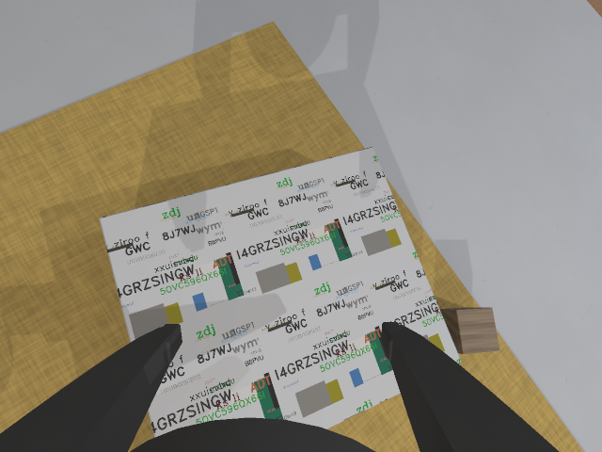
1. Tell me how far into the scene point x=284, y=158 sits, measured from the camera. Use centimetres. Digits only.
27.2
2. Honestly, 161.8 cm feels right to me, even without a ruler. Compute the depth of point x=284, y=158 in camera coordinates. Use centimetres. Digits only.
27.2
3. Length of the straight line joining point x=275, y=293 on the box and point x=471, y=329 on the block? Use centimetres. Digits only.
14.8
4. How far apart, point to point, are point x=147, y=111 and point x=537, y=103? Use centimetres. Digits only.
37.7
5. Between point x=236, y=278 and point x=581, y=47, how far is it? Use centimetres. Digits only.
46.6
